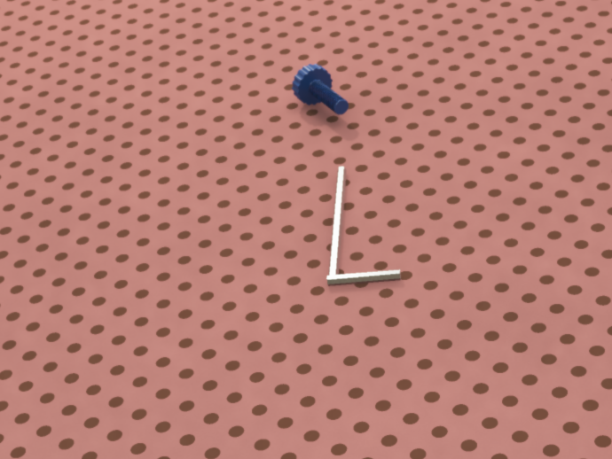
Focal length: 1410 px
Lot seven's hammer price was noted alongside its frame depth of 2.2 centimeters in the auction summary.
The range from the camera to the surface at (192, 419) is 51.9 centimeters.
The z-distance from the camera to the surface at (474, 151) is 62.8 centimeters.
